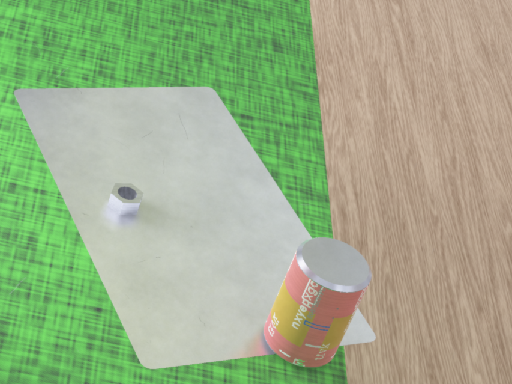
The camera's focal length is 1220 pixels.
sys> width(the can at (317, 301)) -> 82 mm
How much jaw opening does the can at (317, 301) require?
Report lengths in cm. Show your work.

True size ~ 8.2 cm (from the question)
There's nothing to calculate: the width is 8.2 cm.
